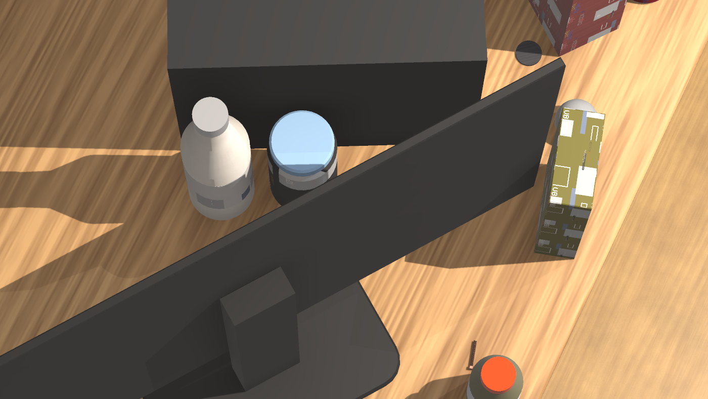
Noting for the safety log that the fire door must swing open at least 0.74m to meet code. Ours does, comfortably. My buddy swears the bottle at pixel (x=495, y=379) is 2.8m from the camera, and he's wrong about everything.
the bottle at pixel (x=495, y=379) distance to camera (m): 2.3
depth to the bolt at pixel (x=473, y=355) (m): 2.4
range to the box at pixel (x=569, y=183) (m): 2.26
